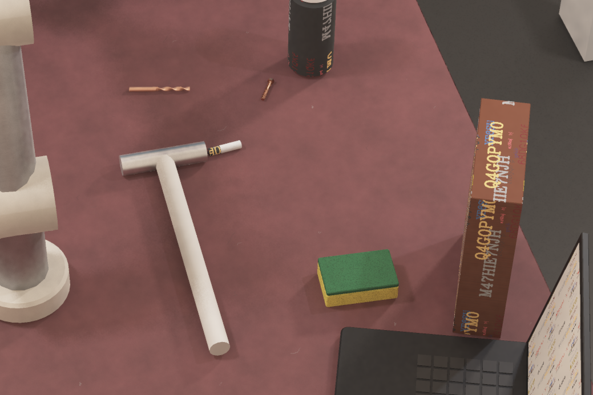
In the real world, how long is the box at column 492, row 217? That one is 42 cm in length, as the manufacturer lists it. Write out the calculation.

Real span: about 42.0 cm (given)
No estimate is needed, so the answer is 42.0 cm.
